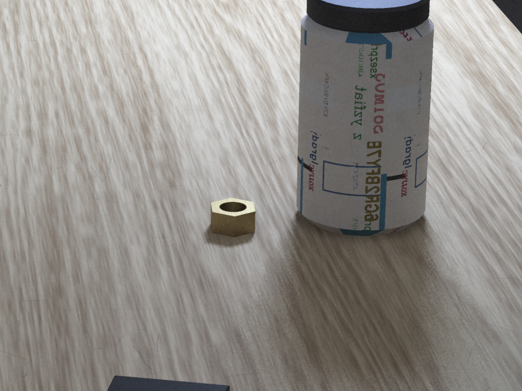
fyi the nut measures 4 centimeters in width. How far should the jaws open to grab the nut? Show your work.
Actual size ≈ 4.0 cm, as given
So the width is 4.0 cm.
